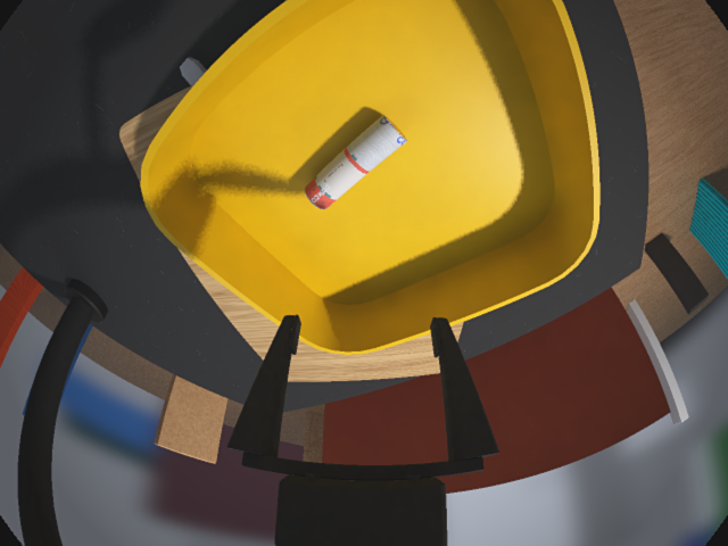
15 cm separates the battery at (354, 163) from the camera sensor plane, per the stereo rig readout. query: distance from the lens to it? The depth is 15 cm.
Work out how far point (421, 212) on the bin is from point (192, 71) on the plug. I get 19 cm.
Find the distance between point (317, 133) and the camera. 15.5 cm.
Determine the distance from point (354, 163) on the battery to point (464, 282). 13.8 cm
